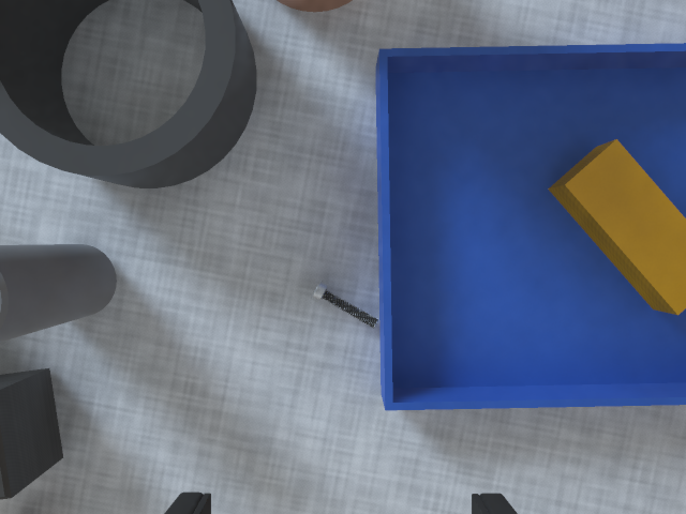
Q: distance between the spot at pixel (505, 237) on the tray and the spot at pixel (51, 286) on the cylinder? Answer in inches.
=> approximately 7.1 inches
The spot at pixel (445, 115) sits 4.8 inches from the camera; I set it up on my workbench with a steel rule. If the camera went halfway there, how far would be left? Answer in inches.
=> 2.4 inches
